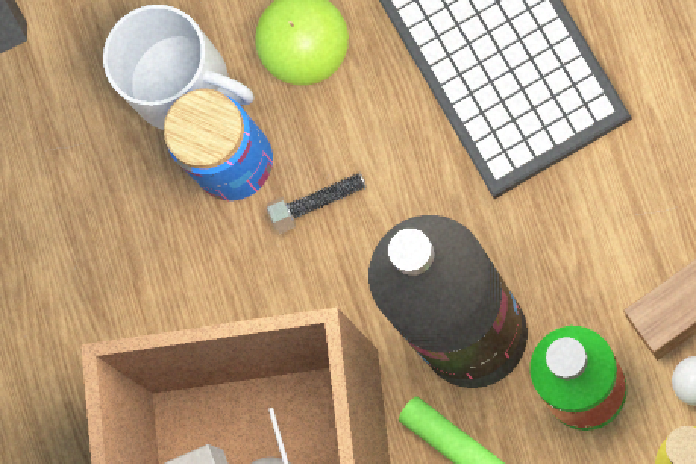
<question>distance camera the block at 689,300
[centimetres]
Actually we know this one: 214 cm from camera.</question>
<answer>214 cm.</answer>
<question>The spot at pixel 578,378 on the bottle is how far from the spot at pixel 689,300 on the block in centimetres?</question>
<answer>Approximately 14 cm.</answer>
